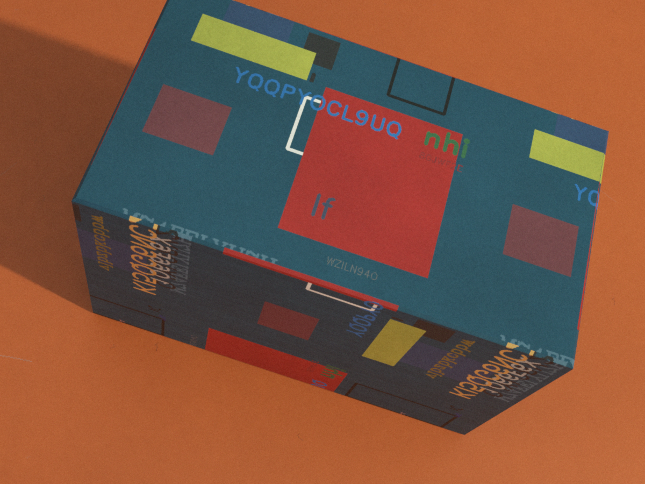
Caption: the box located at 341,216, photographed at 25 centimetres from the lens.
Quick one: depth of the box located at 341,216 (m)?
0.25 m

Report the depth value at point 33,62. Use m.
0.364 m

